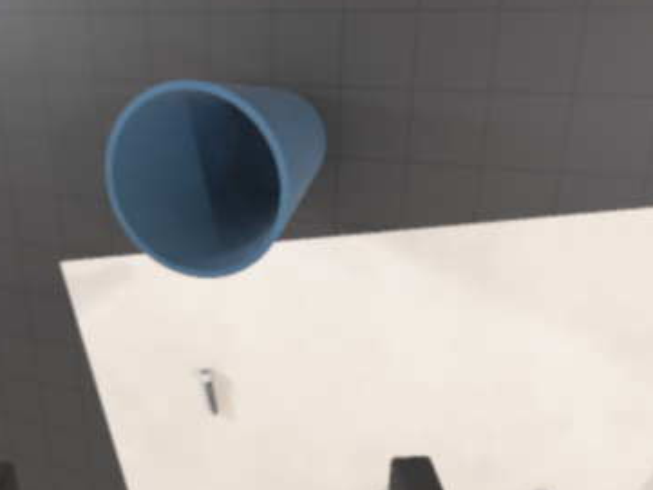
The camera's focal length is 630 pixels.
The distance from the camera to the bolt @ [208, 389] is 37 cm.
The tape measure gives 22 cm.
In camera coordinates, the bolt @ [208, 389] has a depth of 22 cm.
